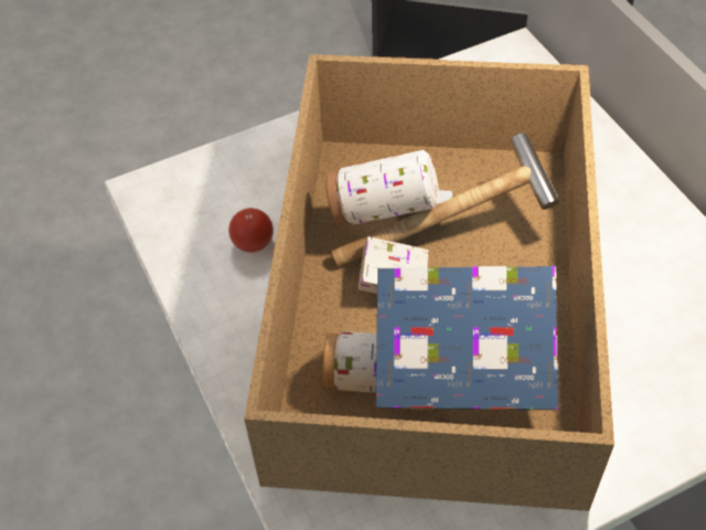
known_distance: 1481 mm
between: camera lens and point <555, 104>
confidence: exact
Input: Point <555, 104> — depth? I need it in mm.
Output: 1481
